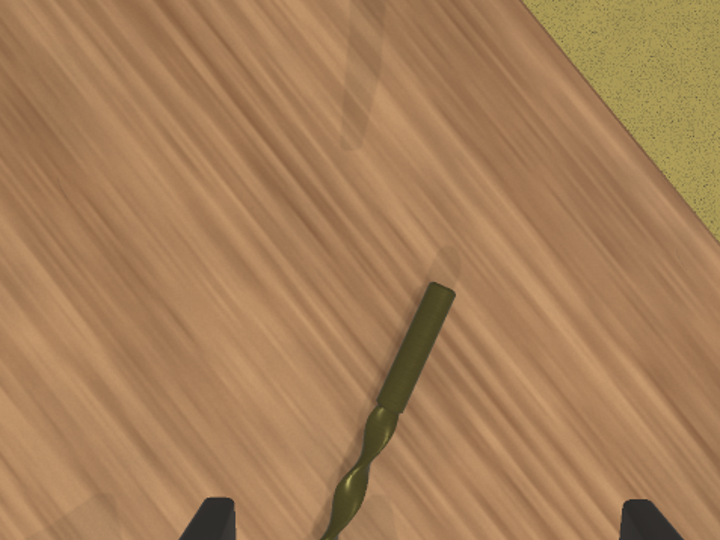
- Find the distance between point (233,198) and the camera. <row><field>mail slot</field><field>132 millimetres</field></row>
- 223 millimetres
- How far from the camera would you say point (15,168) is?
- 226 millimetres
